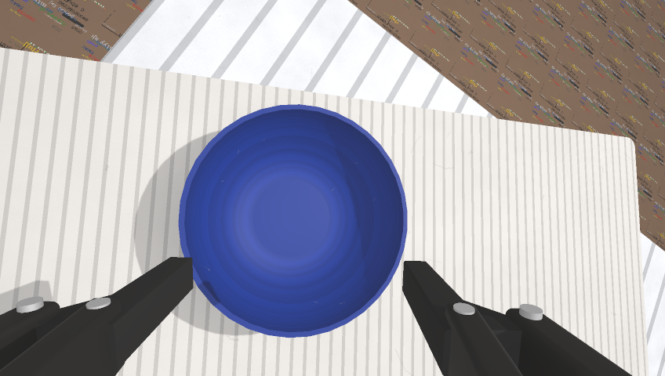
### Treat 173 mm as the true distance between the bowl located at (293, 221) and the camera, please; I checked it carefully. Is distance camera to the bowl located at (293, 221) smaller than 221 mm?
yep

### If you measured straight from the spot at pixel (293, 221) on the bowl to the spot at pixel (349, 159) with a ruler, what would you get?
42 mm

